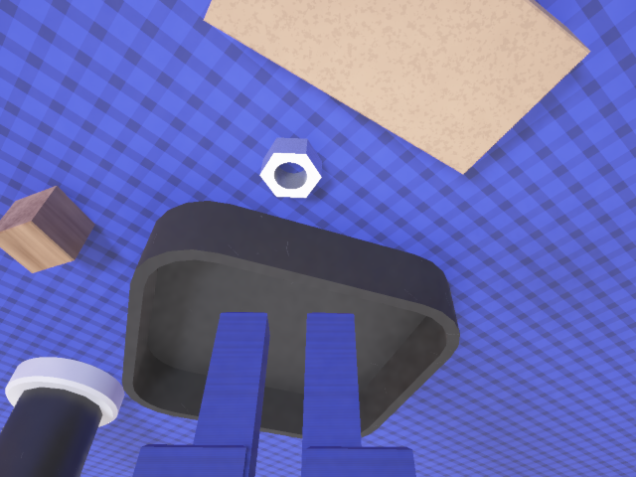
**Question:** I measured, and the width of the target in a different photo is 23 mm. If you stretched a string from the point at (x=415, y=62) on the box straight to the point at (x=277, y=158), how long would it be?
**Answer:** 76 mm.

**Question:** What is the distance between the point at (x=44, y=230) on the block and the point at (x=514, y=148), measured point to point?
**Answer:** 236 mm.

